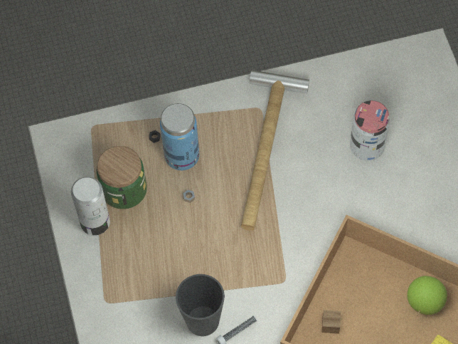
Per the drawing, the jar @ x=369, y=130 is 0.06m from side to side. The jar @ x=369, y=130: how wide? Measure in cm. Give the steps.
Actual size ≈ 6.0 cm, as given
No estimate is needed, so the answer is 6.0 cm.
